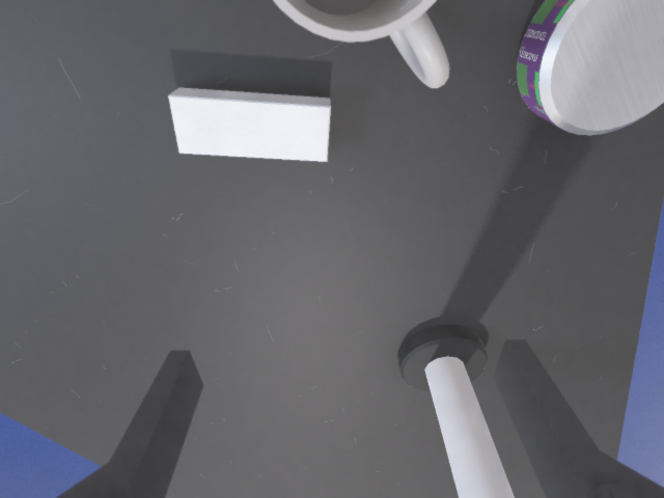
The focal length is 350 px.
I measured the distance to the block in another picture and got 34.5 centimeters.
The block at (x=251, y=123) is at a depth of 20.9 centimeters.
